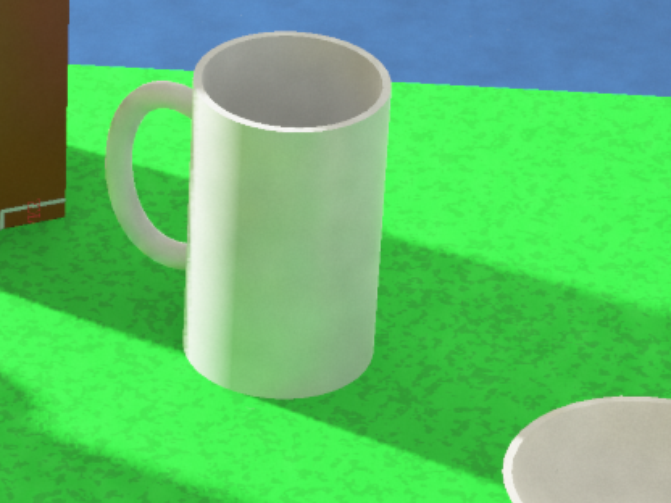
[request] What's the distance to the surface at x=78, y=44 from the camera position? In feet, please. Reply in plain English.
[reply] I'd estimate 11.9 ft.
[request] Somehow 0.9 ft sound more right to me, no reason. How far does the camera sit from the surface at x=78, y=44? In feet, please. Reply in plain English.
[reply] Looks like 11.9 ft.
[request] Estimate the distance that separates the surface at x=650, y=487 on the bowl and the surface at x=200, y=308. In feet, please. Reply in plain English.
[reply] 0.6 ft
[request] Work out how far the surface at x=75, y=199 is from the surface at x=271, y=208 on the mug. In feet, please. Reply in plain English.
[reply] Roughly 0.5 ft.
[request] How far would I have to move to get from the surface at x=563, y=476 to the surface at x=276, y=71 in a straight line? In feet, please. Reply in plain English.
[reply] It's about 0.6 ft.
